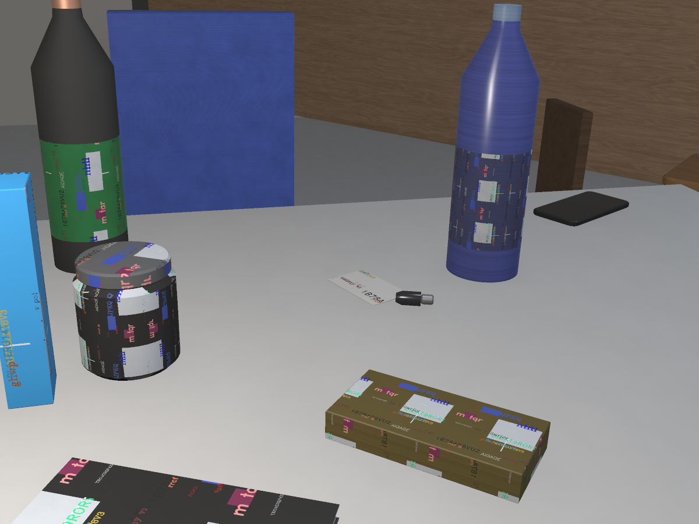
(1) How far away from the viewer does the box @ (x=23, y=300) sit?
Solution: 628 millimeters
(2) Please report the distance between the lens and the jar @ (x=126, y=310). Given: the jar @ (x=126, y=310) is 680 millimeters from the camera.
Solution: 680 millimeters
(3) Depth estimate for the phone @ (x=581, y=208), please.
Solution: 1190 millimeters
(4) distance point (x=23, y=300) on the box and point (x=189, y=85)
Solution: 1660 millimeters
